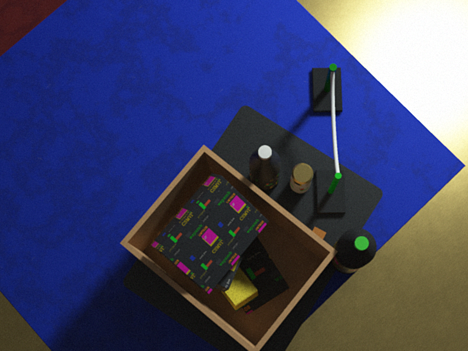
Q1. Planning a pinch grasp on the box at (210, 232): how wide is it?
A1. 0.22m

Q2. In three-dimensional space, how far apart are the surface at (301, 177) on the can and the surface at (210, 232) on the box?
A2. 0.29m

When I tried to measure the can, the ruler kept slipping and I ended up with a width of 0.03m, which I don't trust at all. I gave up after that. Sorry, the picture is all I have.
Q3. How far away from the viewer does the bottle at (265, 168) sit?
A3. 1.78m

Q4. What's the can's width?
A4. 0.05m

